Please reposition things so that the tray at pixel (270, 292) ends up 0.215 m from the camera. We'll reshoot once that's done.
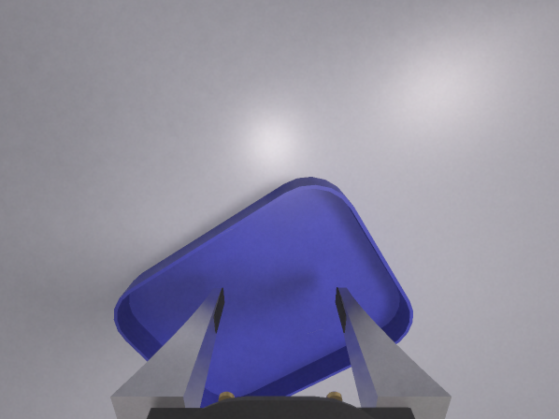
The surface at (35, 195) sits 0.171 m from the camera.
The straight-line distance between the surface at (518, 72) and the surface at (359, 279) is 0.144 m.
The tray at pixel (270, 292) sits 0.193 m from the camera.
